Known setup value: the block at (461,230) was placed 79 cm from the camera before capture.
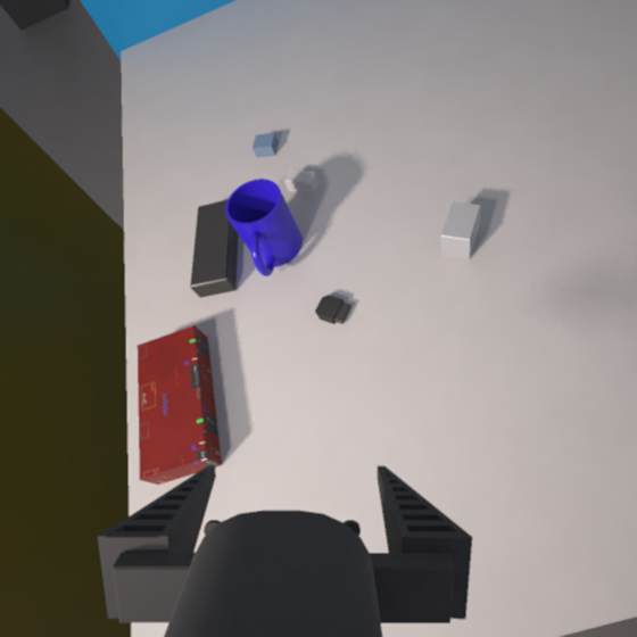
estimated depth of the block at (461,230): 79 cm
